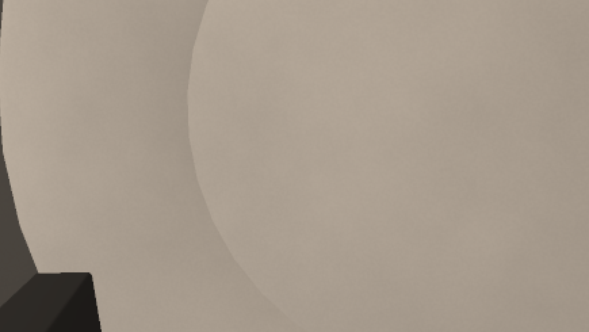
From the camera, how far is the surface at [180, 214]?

198 millimeters

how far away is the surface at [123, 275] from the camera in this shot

201 millimeters

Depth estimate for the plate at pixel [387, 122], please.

179 millimeters

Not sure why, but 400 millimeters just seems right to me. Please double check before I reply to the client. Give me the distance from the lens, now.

179 millimeters

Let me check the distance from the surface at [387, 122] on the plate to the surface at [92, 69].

86 millimeters

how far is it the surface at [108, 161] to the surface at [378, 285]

86 millimeters

